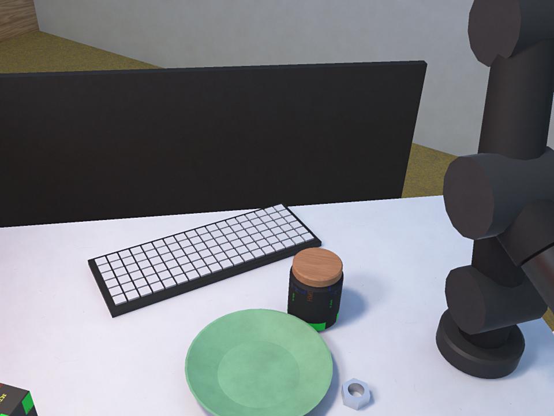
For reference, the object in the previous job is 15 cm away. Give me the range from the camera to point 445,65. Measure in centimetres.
Around 286.1 cm.
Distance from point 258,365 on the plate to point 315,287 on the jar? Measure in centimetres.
12.8 cm or so.
